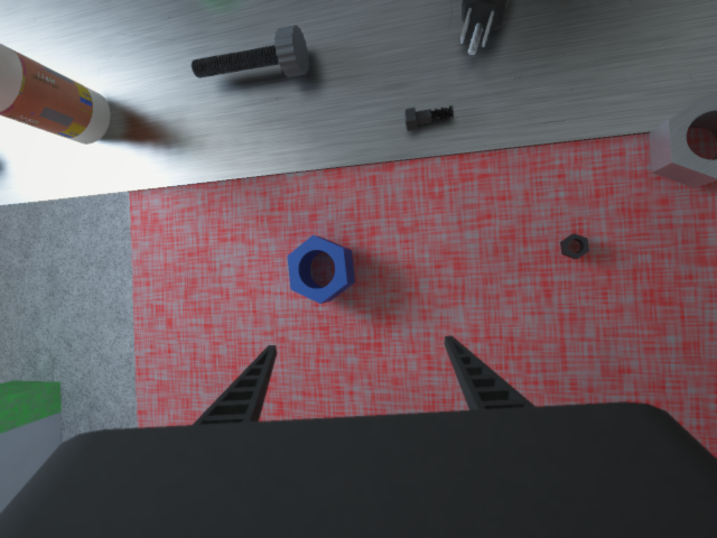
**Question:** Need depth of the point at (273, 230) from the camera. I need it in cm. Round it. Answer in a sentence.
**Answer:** The depth is 27 centimetres.

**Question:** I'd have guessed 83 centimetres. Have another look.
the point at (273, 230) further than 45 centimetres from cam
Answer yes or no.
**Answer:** No.

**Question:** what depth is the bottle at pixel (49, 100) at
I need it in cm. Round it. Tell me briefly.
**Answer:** Depth: 26 centimetres.

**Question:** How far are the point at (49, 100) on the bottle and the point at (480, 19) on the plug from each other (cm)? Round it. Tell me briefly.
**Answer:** About 29 centimetres apart.

